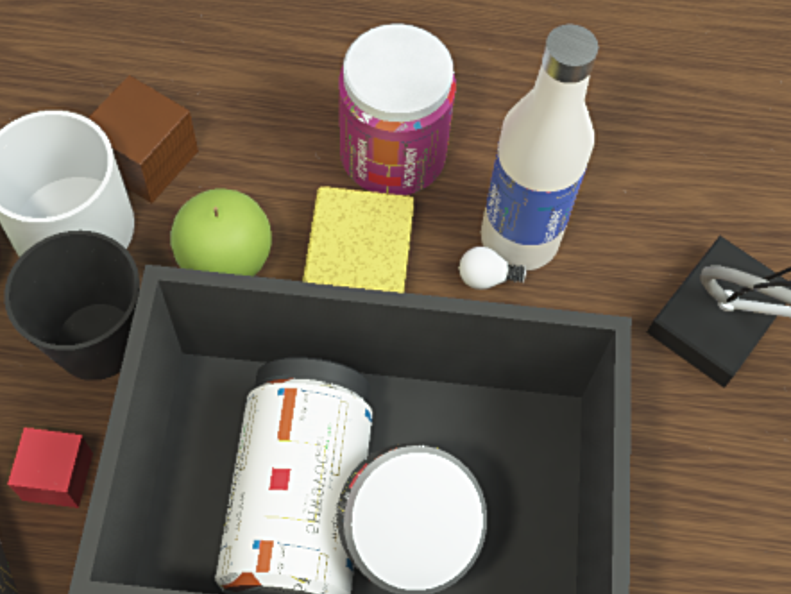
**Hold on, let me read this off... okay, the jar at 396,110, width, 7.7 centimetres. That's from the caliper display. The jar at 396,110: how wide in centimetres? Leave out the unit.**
7.7

